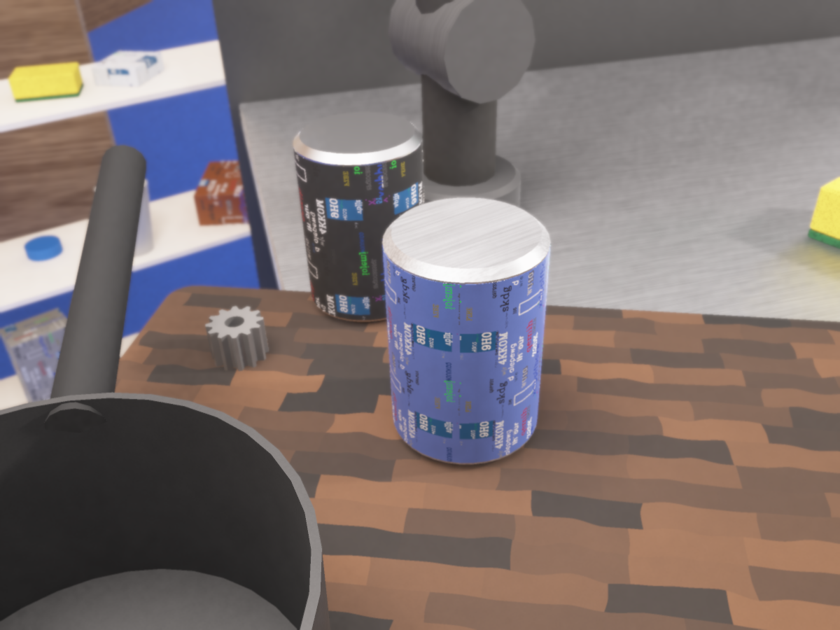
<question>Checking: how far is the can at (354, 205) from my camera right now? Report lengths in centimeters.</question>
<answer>43.2 centimetres</answer>
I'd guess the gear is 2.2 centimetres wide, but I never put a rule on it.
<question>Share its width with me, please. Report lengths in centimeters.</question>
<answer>3.2 centimetres</answer>
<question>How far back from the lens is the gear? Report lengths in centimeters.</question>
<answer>43.4 centimetres</answer>
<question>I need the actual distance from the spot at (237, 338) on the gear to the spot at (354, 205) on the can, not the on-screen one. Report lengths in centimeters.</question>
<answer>9.8 centimetres</answer>
